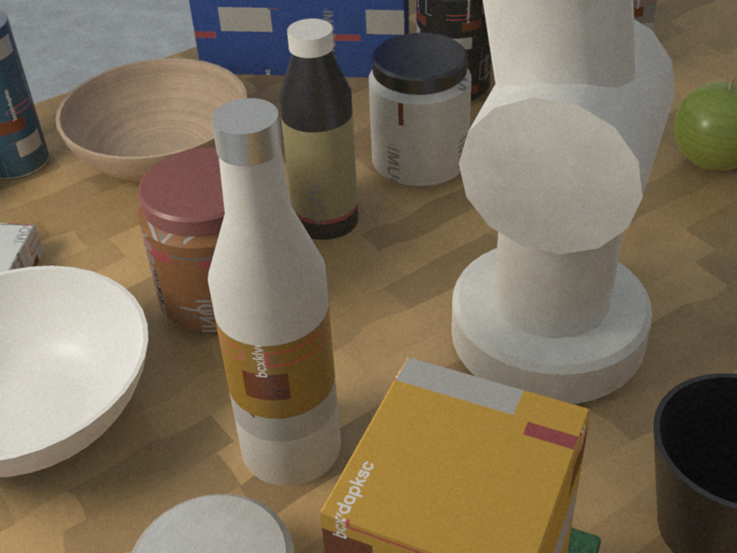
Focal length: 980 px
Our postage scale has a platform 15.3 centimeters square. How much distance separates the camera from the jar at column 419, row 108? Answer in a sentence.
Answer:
That's 72.9 centimeters.
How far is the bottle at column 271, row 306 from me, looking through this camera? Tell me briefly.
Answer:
Looks like 47.8 centimeters.
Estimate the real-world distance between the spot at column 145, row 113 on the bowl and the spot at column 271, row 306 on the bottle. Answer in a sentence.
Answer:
It's about 43.9 centimeters.
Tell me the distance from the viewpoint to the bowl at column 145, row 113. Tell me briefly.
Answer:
About 86.1 centimeters from the camera.
